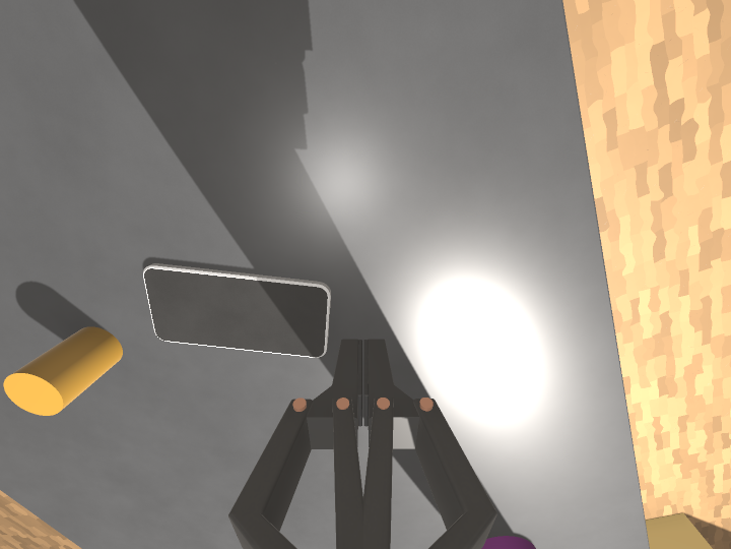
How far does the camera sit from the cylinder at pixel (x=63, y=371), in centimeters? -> 24.7 centimeters.
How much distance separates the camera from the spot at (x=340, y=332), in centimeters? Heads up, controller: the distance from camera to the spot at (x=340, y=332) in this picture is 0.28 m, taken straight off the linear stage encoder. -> 28 centimeters.
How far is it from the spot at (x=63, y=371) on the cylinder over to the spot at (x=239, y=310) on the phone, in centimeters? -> 14 centimeters.
